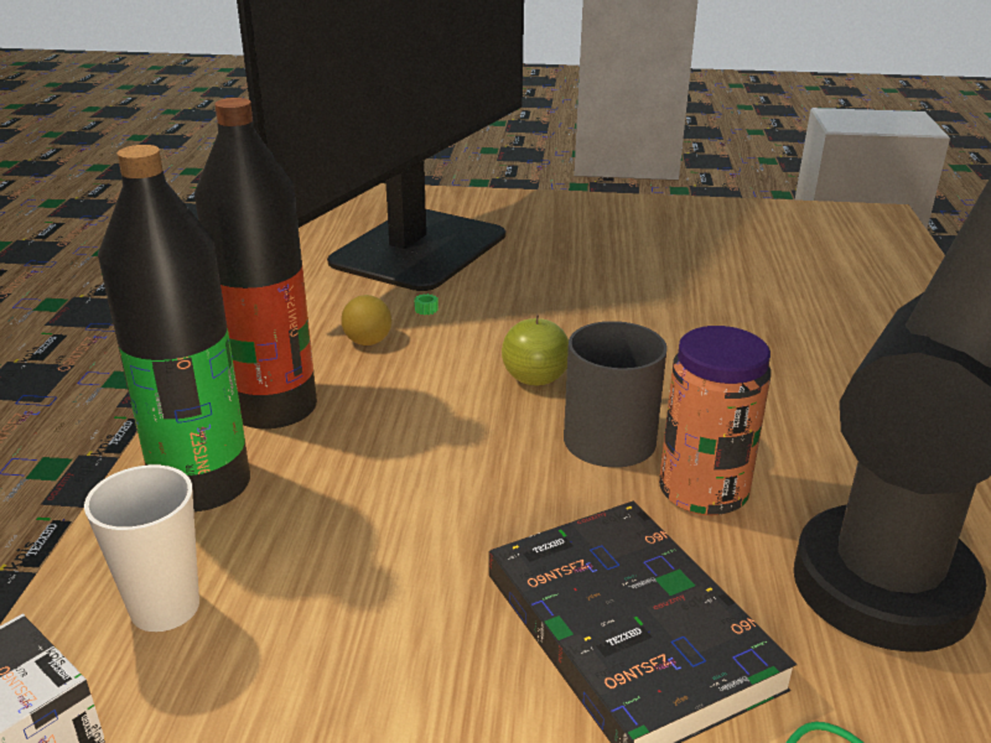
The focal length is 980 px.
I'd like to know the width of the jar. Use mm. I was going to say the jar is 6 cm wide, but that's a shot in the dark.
78 mm
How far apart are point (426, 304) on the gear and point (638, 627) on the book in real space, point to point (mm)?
561 mm
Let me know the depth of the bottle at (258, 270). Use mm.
877 mm
